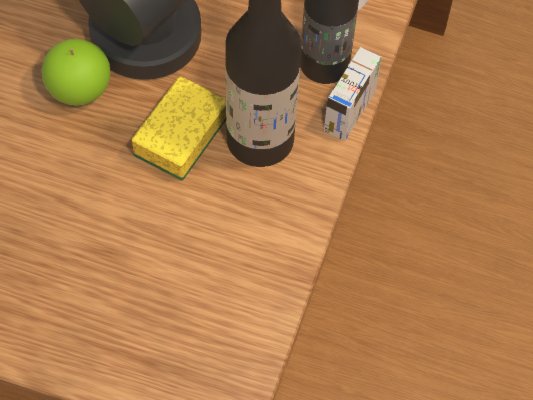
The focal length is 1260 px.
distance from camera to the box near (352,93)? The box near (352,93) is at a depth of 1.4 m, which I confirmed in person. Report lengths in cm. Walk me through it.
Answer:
Distance from the camera: about 140.0 cm, as given
There's nothing to calculate: the depth is 140.0 cm.
